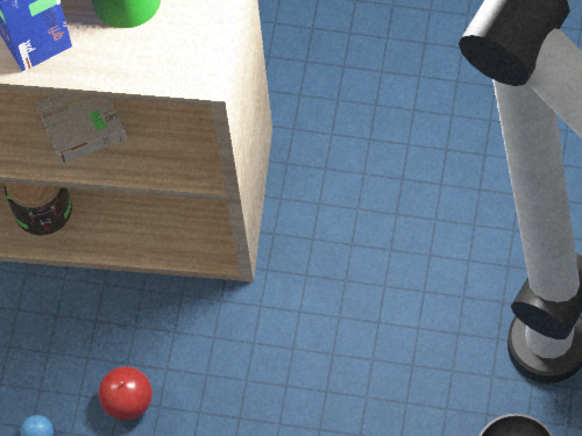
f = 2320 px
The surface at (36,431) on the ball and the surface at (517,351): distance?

About 0.6 m

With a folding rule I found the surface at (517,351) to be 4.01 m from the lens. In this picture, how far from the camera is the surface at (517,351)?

4.01 m

